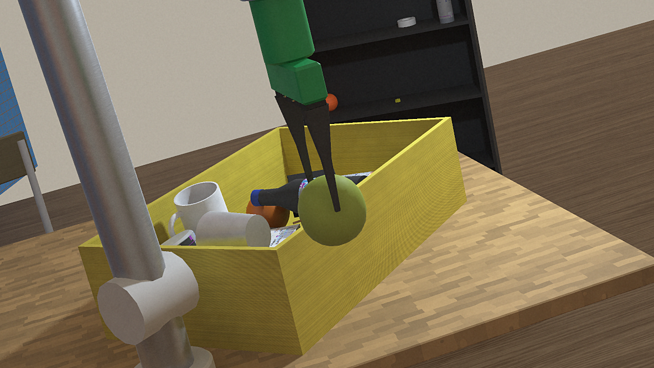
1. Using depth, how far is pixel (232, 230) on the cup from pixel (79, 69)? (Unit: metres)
0.38 m
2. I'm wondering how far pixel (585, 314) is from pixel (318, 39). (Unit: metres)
1.25 m
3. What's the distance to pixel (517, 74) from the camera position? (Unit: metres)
6.53 m
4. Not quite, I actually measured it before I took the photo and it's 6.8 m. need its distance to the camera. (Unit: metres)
6.8 m
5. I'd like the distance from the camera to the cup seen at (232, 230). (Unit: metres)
1.72 m
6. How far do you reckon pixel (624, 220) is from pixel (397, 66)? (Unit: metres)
1.19 m
